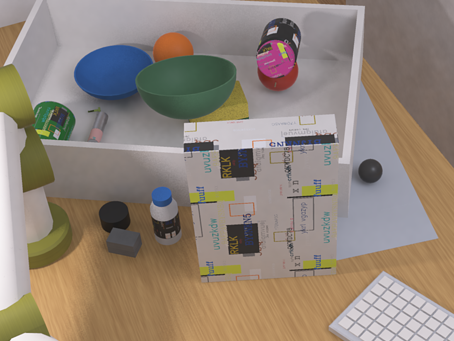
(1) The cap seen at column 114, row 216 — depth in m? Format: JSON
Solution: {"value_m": 1.51}
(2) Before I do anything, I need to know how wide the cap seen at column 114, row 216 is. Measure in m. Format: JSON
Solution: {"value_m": 0.05}
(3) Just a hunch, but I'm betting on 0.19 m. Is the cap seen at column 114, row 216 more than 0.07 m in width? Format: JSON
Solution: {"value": false}
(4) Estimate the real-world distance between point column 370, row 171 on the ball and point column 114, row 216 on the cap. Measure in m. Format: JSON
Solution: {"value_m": 0.41}
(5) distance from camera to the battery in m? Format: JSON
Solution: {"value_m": 1.66}
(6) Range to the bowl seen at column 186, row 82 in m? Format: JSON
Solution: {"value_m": 1.68}
